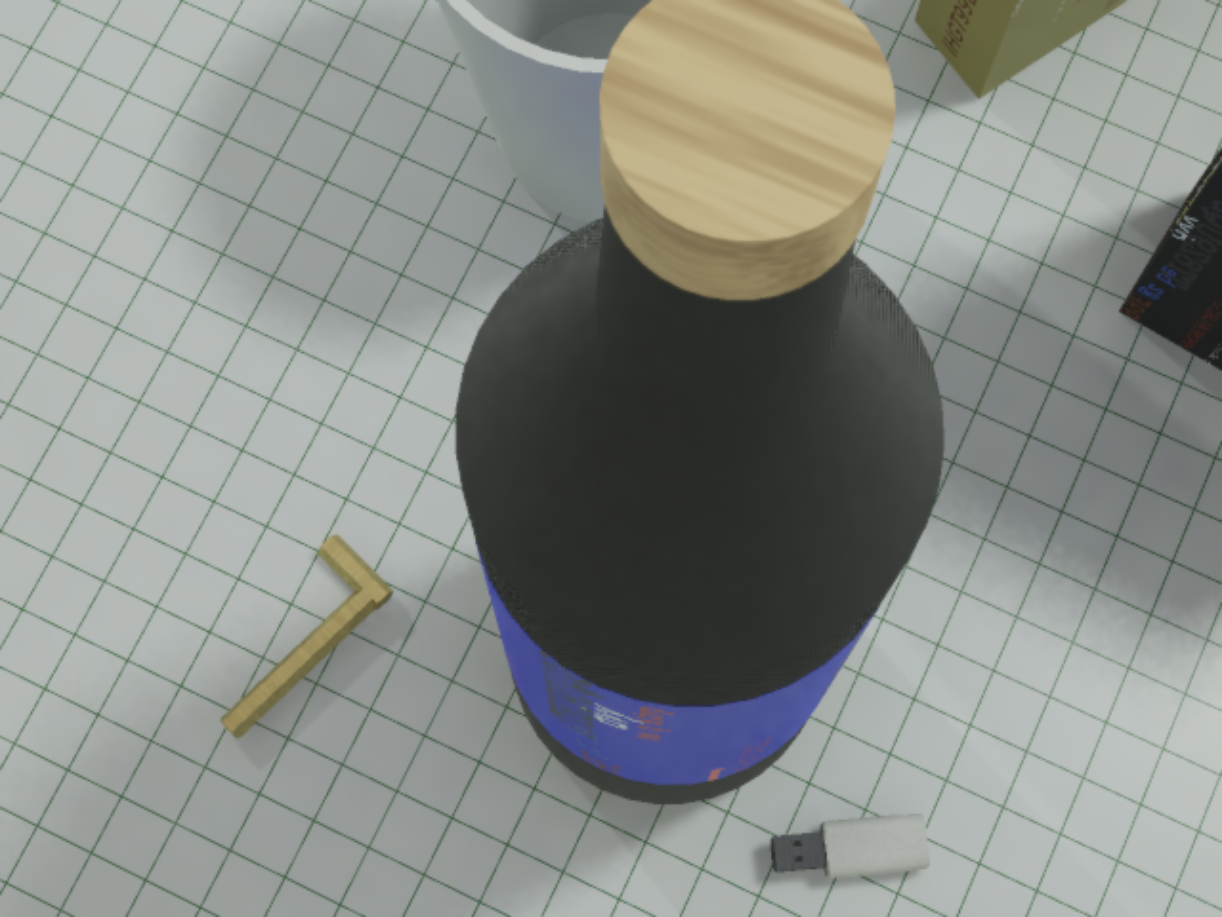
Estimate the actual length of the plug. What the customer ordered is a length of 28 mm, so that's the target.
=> Estimated 36 mm.
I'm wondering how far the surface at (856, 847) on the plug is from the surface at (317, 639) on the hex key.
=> Roughly 136 mm.
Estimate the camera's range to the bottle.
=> About 258 mm from the camera.
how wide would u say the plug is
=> The plug: about 13 mm.
